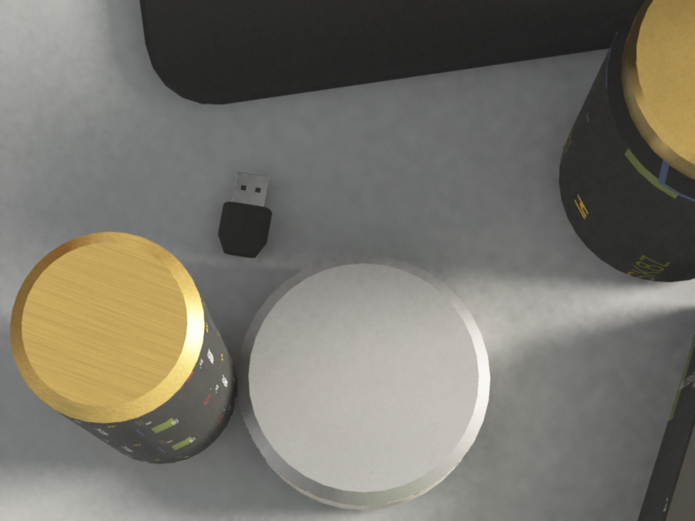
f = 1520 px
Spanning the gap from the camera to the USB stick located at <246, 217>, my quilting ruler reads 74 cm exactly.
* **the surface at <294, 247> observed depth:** 75 cm
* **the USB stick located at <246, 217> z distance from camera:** 74 cm
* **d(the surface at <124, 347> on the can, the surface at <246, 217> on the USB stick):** 19.4 cm
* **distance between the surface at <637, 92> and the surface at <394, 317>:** 17 cm
